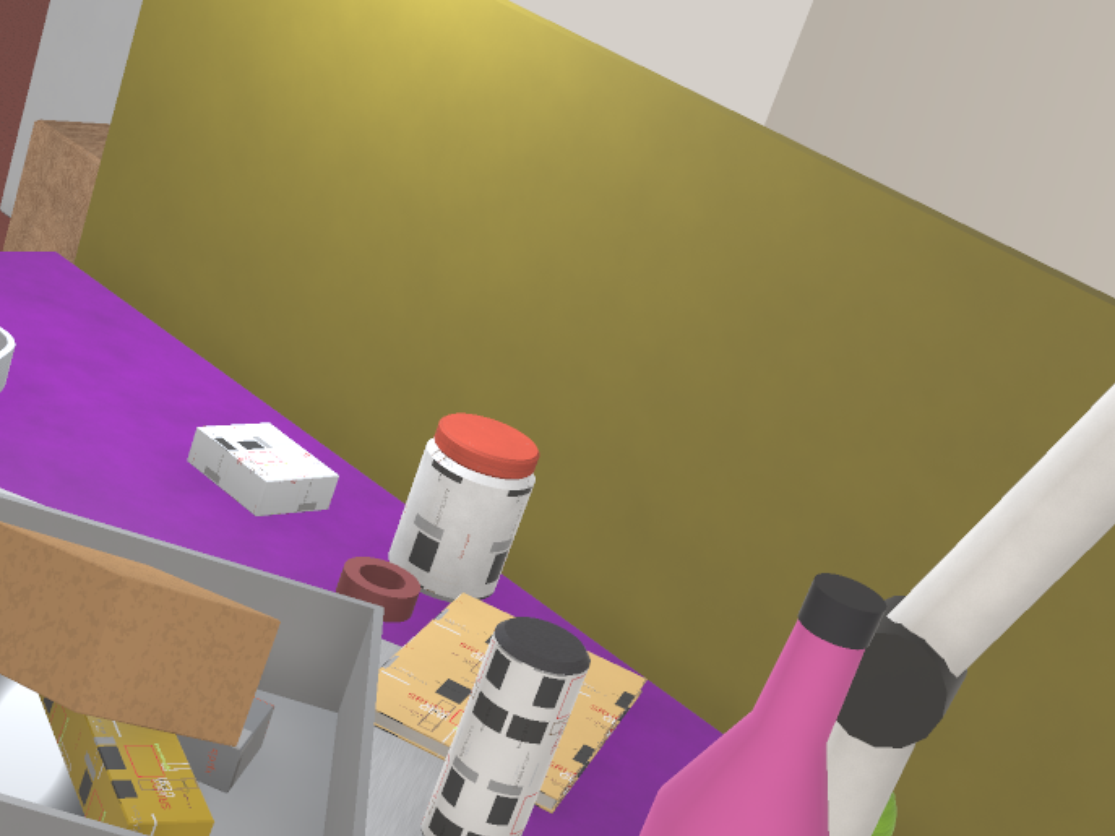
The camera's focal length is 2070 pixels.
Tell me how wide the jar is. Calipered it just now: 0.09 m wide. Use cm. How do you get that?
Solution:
Real size = 9.0 cm (as stated)
Answer: 9.0 cm
